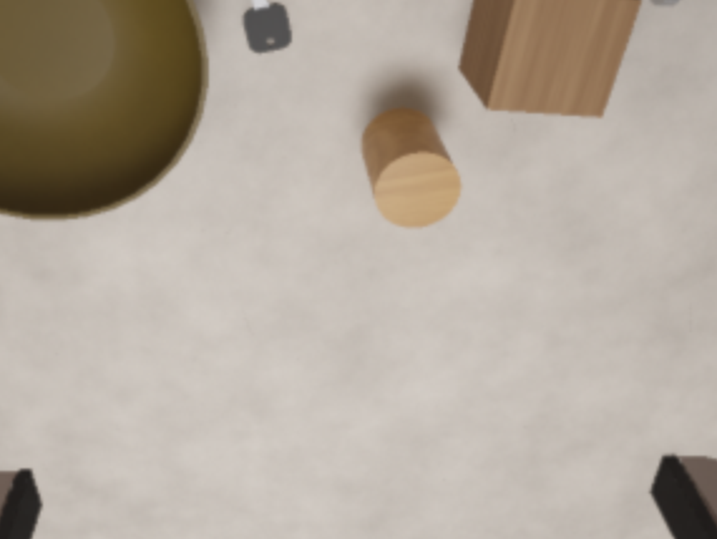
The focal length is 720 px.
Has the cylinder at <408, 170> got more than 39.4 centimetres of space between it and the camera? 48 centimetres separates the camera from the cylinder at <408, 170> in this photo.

yes

